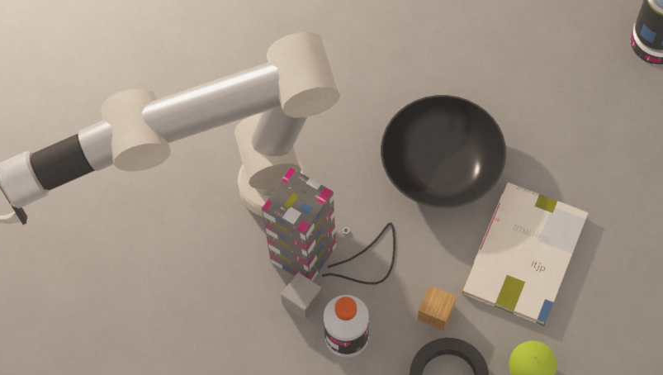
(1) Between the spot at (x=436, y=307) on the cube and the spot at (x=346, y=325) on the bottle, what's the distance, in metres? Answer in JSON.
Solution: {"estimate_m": 0.15}
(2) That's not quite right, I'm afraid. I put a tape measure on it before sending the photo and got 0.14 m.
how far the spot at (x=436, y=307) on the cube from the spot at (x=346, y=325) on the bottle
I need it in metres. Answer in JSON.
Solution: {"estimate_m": 0.14}
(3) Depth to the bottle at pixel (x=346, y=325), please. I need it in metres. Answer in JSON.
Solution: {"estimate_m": 1.82}
